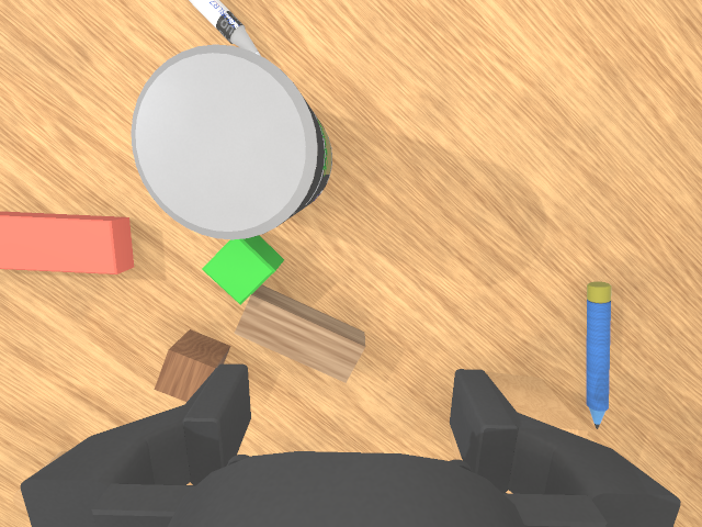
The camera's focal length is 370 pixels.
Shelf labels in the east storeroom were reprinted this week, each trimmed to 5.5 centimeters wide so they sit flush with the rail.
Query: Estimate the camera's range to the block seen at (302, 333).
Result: 25.3 centimeters
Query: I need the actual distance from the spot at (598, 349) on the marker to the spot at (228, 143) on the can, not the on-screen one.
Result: 27.9 centimeters
